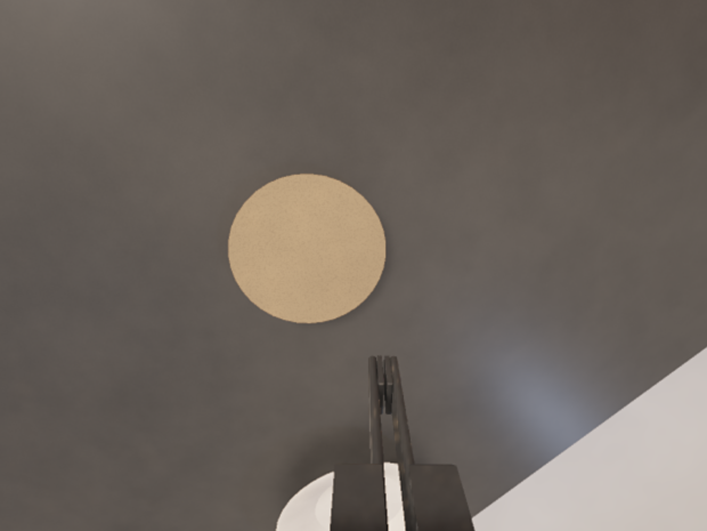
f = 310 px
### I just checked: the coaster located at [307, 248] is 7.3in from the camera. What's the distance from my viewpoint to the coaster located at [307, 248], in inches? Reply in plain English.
7.3in.

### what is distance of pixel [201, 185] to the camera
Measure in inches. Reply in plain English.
6.6in.

